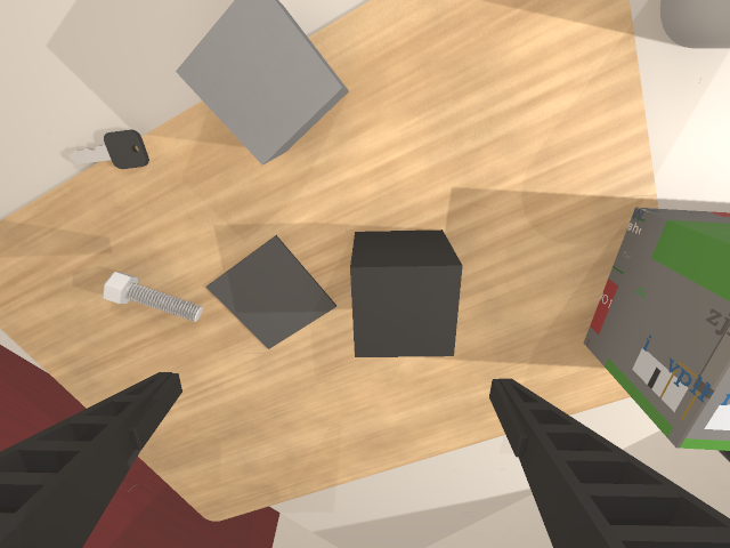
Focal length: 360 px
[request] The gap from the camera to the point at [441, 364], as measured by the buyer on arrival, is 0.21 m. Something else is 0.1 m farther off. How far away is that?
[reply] 0.31 m
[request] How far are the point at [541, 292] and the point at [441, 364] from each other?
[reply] 0.068 m
